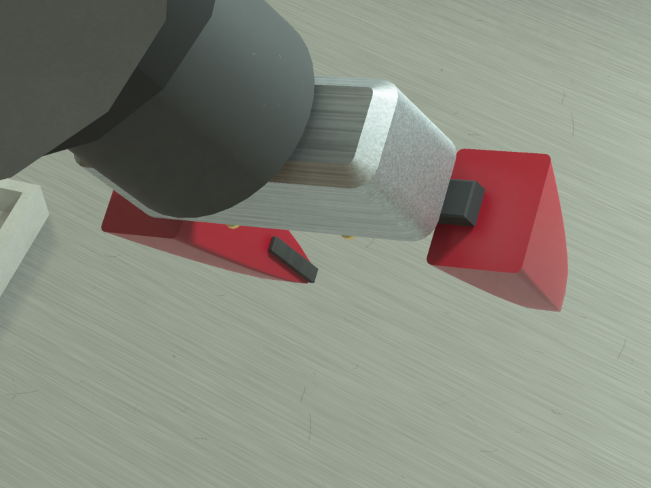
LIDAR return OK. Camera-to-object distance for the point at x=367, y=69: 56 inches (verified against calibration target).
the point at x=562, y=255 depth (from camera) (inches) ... 27.5
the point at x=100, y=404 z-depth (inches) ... 49.5
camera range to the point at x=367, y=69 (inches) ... 56
